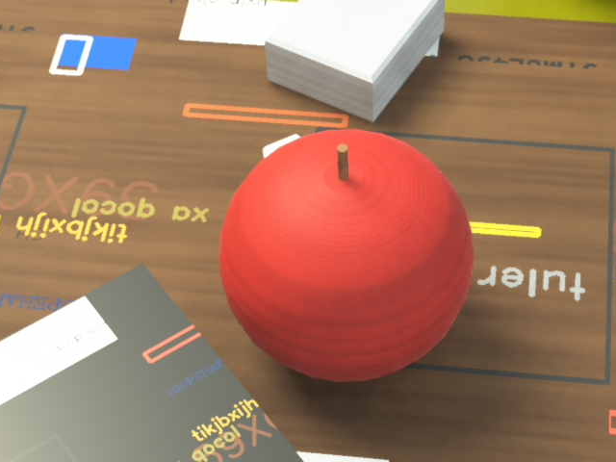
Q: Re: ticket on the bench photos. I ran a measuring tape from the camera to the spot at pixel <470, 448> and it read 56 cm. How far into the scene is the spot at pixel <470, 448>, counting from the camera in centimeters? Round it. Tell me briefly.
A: That's 56 cm.
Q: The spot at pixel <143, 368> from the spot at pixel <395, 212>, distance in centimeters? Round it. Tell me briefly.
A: It comes to 10 cm.
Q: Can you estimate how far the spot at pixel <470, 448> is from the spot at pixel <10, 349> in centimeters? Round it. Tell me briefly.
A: Straight line: 16 cm.
